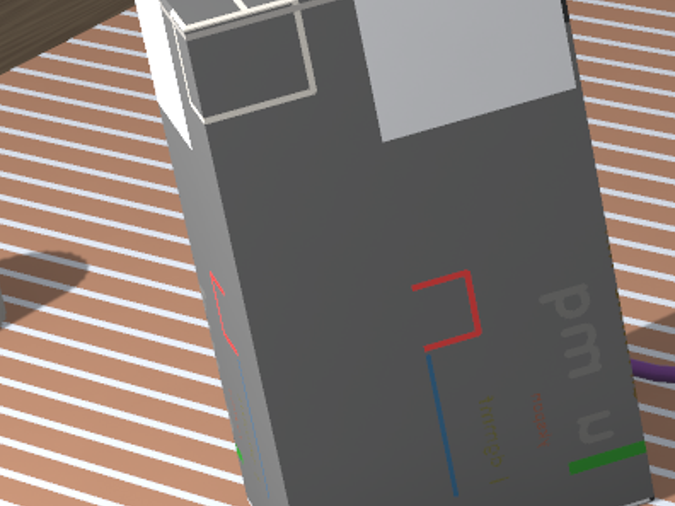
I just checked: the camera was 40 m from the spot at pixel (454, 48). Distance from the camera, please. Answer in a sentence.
It looks closer to 39.9 in, so I'd double-check that 40 m.
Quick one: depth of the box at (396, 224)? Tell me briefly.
Maybe 40.3 in.
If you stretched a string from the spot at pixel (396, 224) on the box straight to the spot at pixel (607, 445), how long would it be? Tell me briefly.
Roughly 3.5 in.
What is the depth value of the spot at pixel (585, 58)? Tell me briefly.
53.8 in, roughly.
